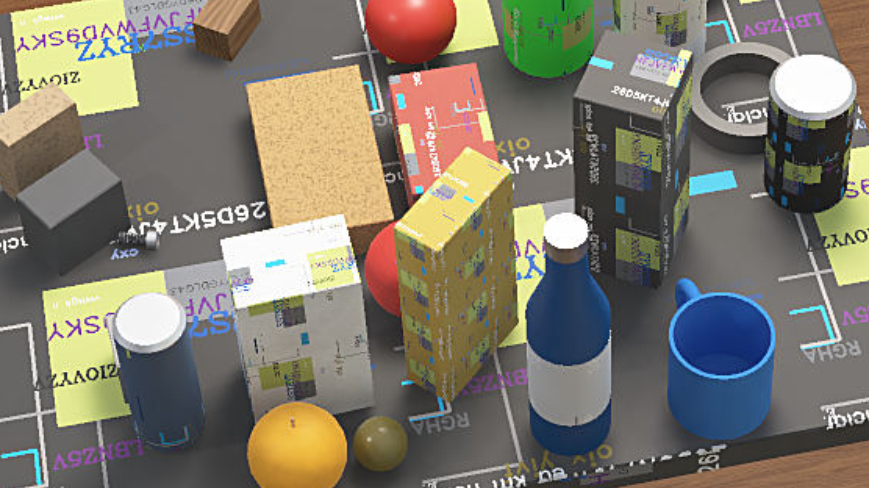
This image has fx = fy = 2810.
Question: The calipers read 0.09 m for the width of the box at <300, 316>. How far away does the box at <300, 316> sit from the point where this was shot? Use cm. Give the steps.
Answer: Real size ≈ 9.0 cm (from the question)
Edges: (236, 332), (362, 310)
Apparent size = √((362 - 236)² + (332 - 310)²) = 128 px
Distance from the camera = focal length × real size / apparent size = 2810 × 9.0 / 128 = 197.6 cm
